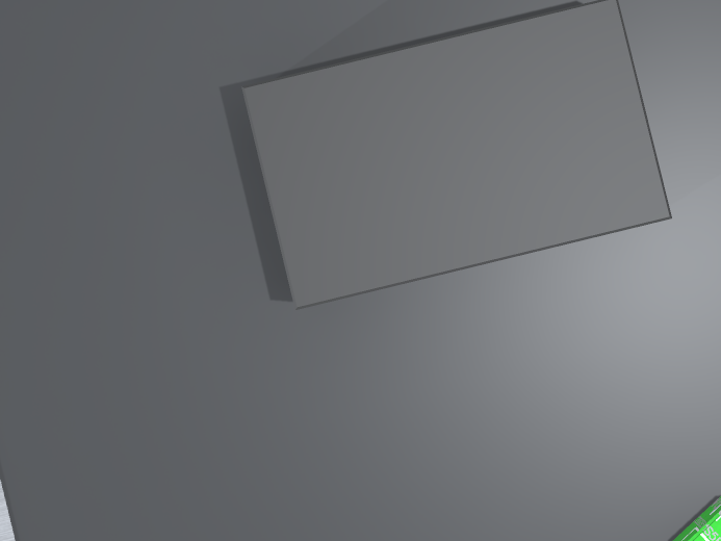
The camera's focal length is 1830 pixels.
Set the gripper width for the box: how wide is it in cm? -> 7
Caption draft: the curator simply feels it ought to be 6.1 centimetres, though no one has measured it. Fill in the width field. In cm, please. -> 7
